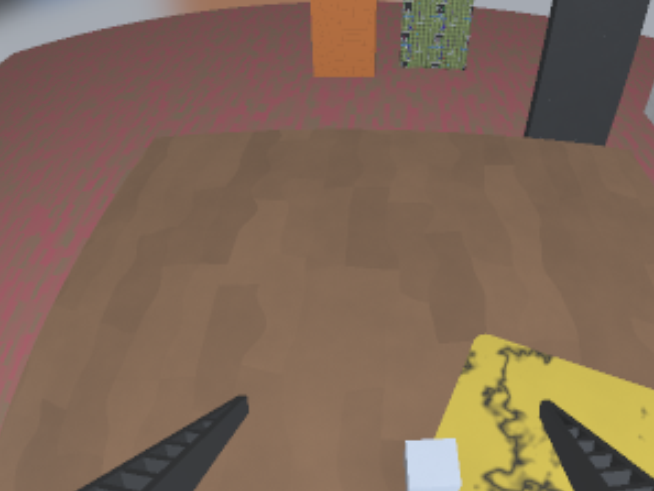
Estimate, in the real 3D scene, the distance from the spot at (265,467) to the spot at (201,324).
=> About 12.2 cm
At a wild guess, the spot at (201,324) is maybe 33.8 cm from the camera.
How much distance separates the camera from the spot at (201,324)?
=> About 33.6 cm
